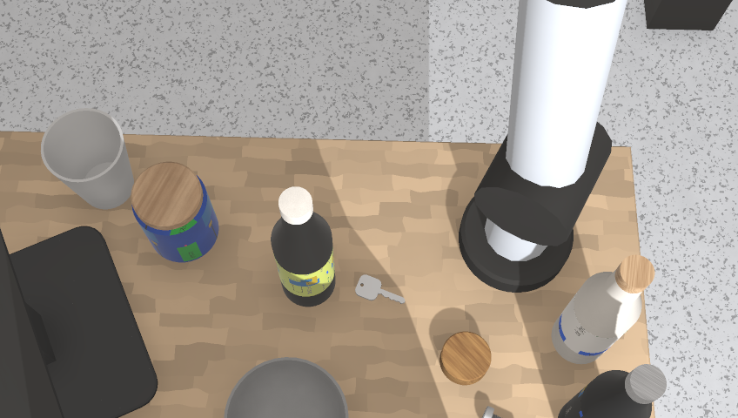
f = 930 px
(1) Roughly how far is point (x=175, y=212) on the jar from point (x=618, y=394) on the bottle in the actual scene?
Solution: 0.463 meters
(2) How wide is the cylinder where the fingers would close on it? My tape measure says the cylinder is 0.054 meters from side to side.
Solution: 0.054 meters
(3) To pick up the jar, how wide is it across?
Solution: 0.074 meters
